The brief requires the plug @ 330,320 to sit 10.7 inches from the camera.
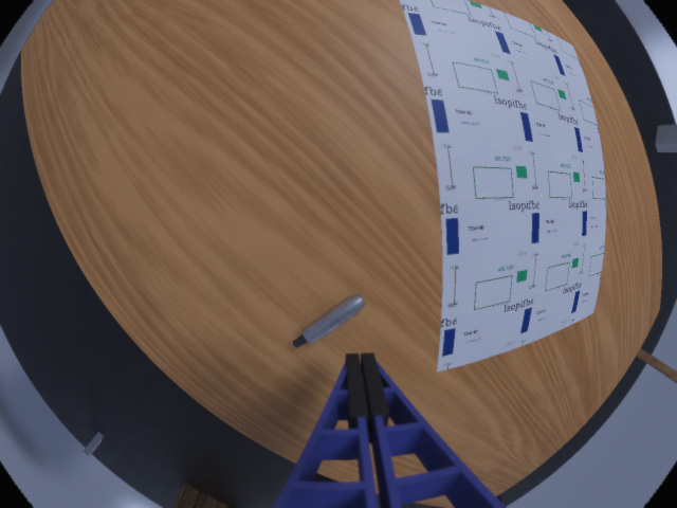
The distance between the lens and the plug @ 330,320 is 5.4 inches.
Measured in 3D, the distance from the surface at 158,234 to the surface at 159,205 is 0.8 inches.
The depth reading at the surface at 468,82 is 4.8 inches.
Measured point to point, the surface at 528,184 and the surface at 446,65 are 4 inches apart.
